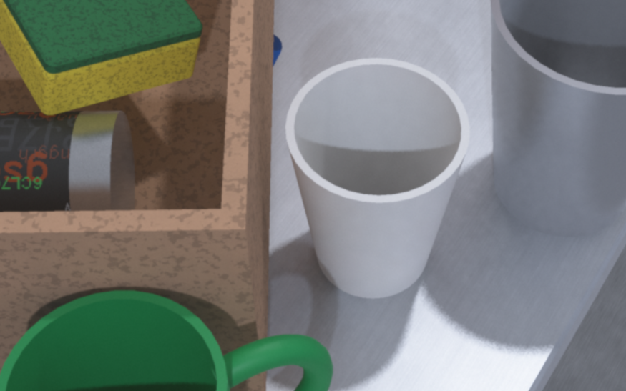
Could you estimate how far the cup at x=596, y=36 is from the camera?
I'd estimate 18.4 in.

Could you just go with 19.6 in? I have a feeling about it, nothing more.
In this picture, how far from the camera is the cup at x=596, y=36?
18.4 in, roughly.

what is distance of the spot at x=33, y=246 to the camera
That's 13.6 in.

